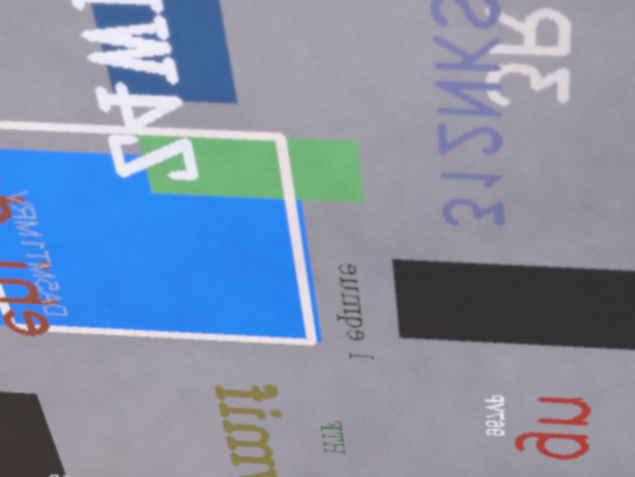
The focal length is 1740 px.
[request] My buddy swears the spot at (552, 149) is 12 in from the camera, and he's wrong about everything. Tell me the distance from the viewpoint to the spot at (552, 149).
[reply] 10.1 in
